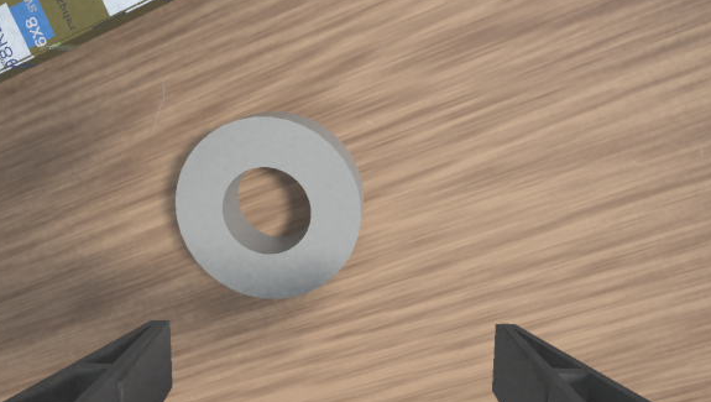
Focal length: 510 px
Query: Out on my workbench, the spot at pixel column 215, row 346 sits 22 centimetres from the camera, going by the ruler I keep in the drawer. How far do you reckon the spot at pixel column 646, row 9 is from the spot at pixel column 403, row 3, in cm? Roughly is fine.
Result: 8 centimetres.
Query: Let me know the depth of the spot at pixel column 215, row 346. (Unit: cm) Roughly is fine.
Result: 22 centimetres.
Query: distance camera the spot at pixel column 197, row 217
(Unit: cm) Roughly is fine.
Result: 18 centimetres.
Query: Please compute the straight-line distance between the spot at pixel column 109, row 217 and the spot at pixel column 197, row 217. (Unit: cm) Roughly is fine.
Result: 5 centimetres.
